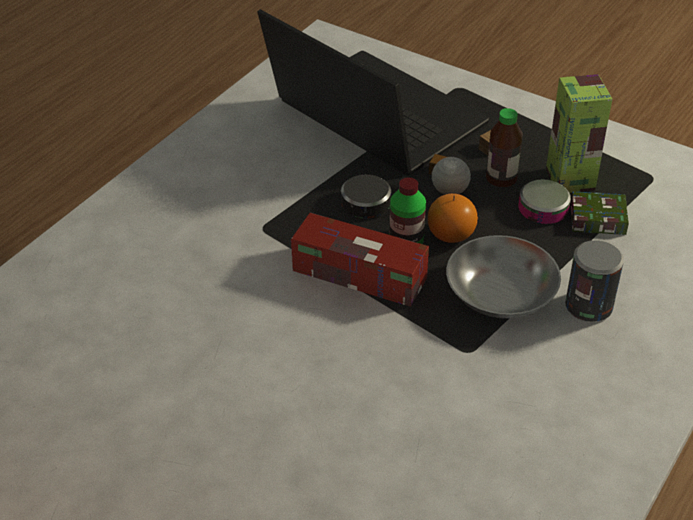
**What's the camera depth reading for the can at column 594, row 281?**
roughly 1.64 metres

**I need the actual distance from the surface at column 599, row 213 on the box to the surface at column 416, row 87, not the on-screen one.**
roughly 0.49 metres

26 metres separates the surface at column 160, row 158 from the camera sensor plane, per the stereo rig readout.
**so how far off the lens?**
26 metres can't be right. It looks like about 2.01 metres.

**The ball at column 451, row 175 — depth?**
roughly 1.88 metres

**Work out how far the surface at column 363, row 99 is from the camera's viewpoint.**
roughly 1.9 metres

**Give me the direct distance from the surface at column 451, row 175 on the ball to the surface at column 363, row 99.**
roughly 0.2 metres

